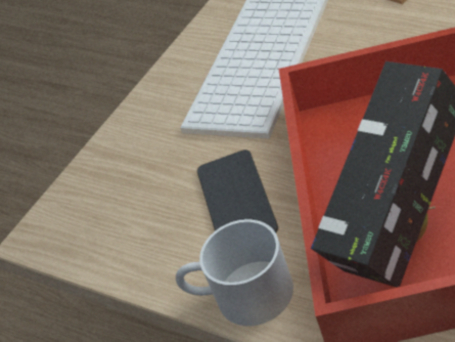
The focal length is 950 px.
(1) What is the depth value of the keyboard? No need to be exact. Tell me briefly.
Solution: Maybe 1.4 meters.
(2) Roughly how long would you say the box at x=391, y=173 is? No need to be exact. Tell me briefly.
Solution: 0.23 meters.
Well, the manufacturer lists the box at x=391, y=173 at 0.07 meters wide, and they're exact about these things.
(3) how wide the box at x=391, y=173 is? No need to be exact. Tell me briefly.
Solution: 0.07 meters
